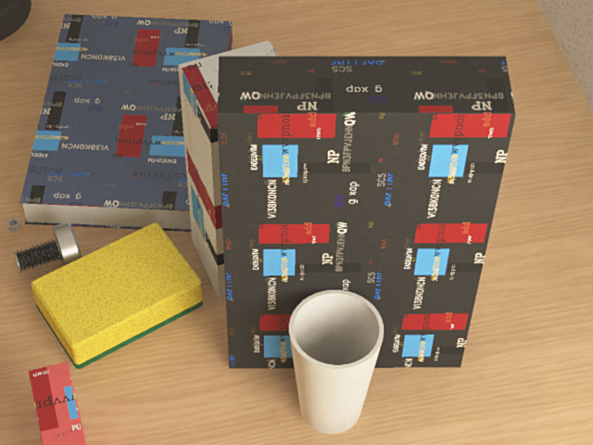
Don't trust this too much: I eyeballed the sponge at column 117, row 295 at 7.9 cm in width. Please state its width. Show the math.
Depth ≈ 100.3 cm
Endpoints: (96, 251), (140, 336)
Span in the image = √((140 − 96)² + (336 − 251)²) = 96 px
Focal length ≈ 1270 px
Actual span = depth × span in the image ÷ focal length = 100.3 × 96 ÷ 1270 = 7.6 cm
